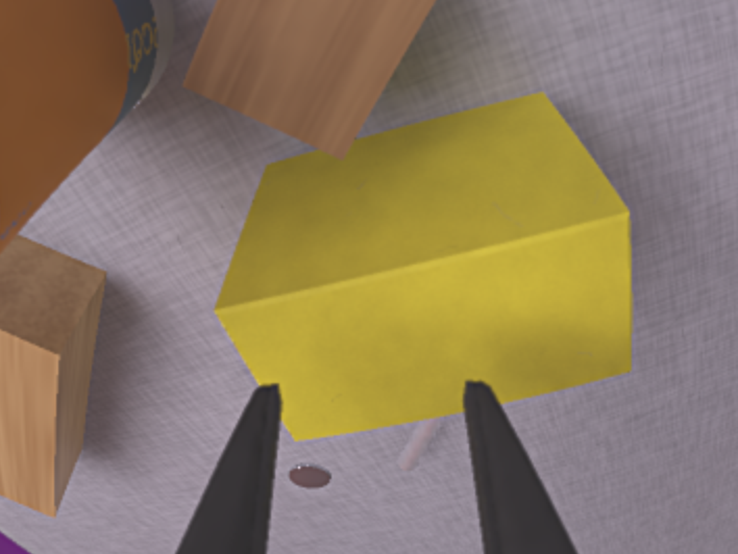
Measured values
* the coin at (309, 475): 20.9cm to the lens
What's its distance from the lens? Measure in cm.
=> 20.9cm
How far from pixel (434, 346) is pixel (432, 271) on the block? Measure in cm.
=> about 1.5cm
